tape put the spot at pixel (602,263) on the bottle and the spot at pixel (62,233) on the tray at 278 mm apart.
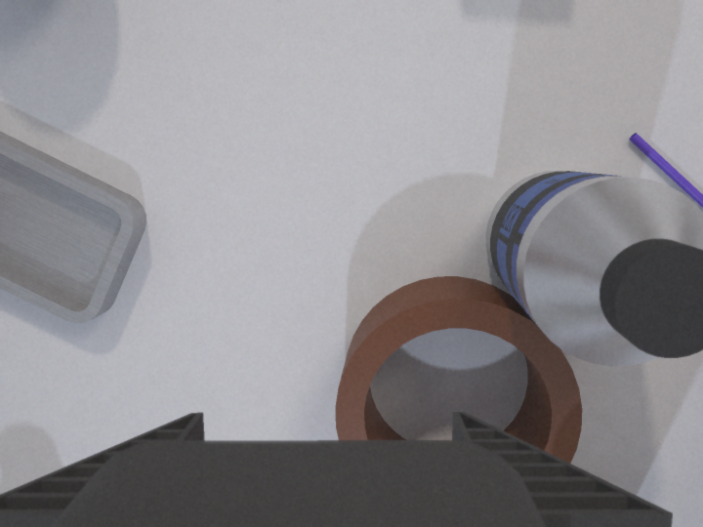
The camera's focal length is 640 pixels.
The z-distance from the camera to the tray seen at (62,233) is 347 mm.
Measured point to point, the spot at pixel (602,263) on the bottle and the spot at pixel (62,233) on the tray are 278 mm apart.
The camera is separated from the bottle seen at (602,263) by 205 mm.
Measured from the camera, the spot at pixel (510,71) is 319 mm away.
